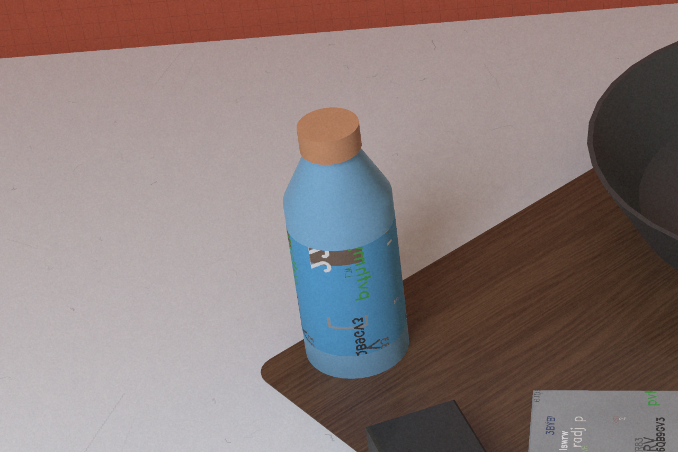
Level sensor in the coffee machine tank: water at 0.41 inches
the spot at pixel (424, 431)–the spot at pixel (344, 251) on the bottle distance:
3.8 inches
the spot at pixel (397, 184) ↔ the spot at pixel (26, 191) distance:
8.8 inches
